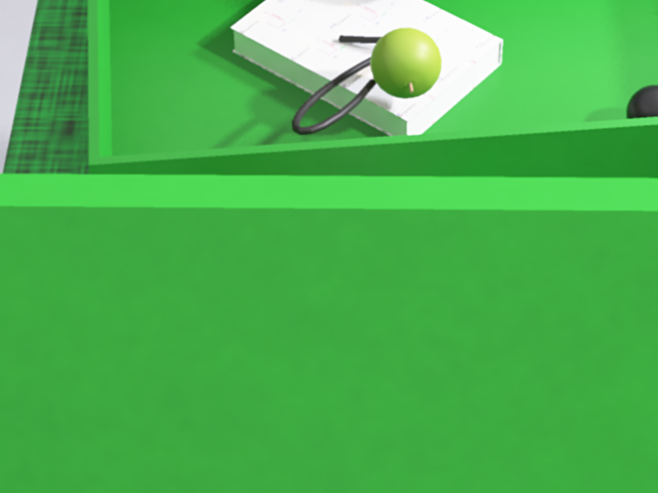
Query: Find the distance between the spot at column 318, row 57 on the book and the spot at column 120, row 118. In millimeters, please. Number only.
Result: 186
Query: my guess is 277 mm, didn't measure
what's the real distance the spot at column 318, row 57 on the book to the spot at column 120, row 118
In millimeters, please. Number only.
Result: 186
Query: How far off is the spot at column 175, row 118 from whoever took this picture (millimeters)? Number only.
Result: 1766
